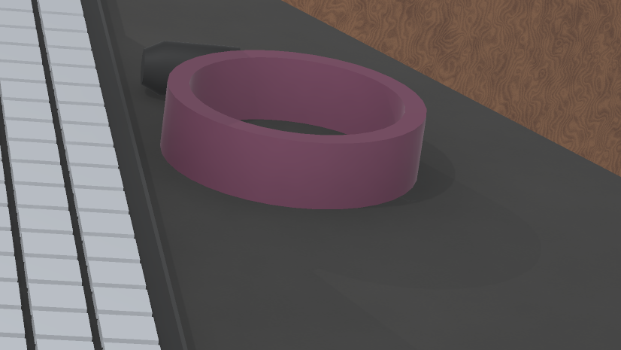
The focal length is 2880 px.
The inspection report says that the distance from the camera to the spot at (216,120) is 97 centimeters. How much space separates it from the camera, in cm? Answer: 97 cm
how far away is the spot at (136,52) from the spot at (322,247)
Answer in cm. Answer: 18.5 cm
